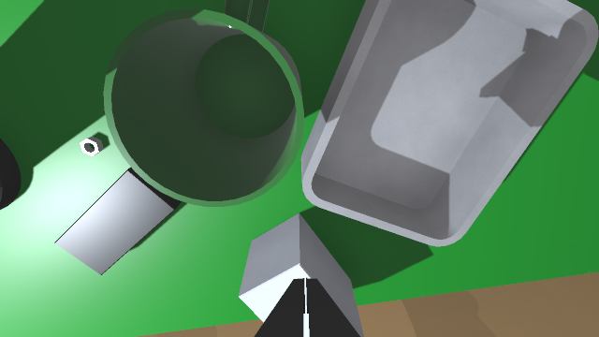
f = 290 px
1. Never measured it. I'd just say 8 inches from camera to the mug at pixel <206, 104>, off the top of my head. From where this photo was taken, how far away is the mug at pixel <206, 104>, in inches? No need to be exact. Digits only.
9
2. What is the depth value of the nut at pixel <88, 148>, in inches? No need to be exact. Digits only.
9
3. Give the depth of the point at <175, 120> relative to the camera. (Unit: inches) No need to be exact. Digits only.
7
